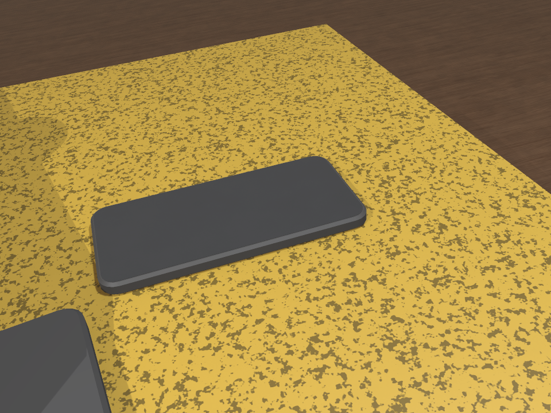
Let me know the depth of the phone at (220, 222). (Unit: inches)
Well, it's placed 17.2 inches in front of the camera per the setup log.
17.2 inches

